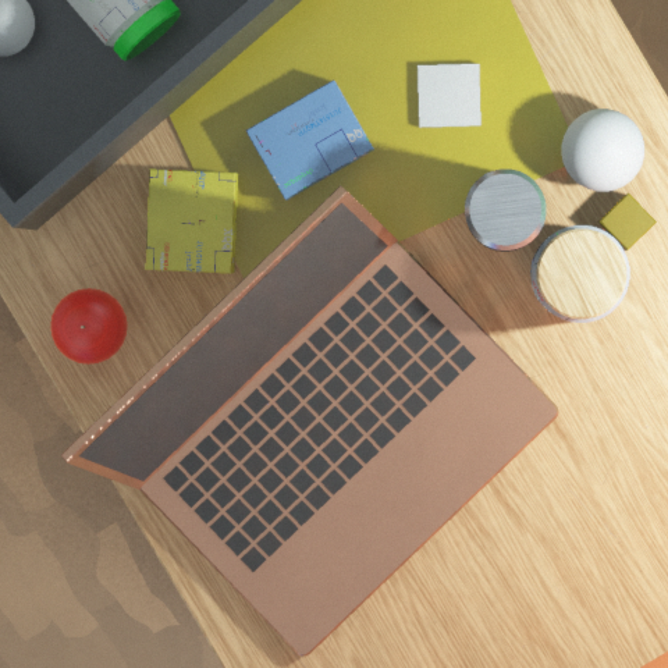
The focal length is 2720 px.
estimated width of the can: 0.07 meters.
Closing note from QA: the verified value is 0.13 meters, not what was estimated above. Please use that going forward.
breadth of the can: 0.13 meters.
